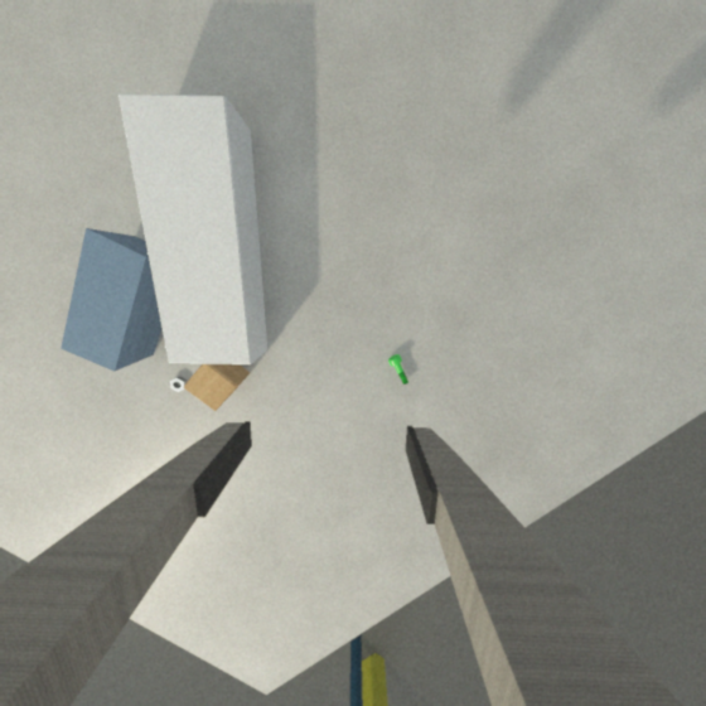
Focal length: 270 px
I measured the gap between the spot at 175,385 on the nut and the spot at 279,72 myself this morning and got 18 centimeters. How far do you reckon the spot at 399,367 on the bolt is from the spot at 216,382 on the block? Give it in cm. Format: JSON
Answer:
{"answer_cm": 10.6}
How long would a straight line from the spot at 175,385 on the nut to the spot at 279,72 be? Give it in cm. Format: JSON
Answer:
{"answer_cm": 18}
